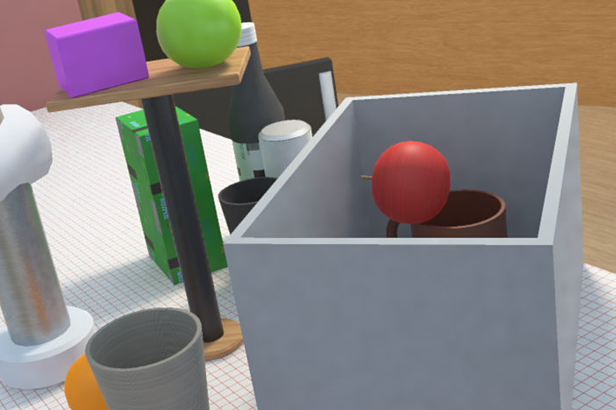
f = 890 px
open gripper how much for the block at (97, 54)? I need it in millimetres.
Probably around 71 millimeters.
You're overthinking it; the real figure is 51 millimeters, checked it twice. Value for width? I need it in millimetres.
51 millimeters, going by the figure you gave.
